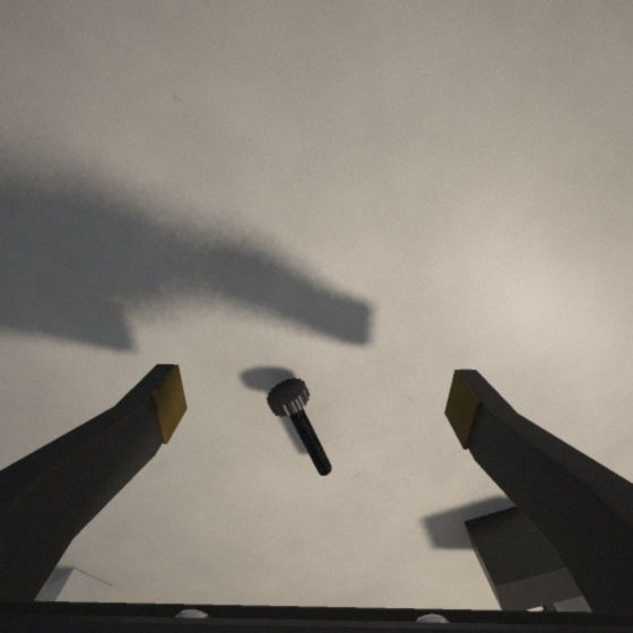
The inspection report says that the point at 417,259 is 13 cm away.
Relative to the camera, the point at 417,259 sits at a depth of 13 cm.
